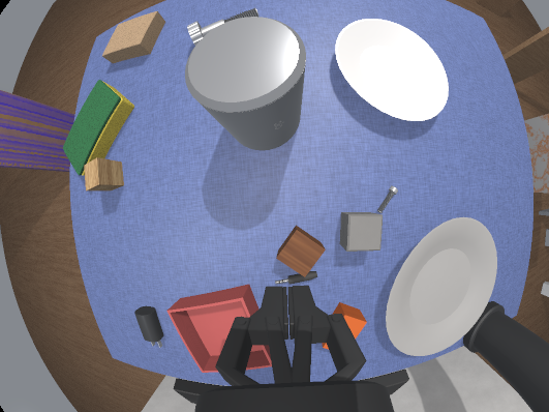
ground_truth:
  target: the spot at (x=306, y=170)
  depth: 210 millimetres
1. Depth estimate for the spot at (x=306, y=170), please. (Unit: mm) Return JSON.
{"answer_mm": 210}
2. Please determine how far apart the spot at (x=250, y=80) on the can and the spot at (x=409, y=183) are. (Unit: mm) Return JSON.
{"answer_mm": 192}
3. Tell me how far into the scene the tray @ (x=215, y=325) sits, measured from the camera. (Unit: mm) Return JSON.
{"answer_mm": 223}
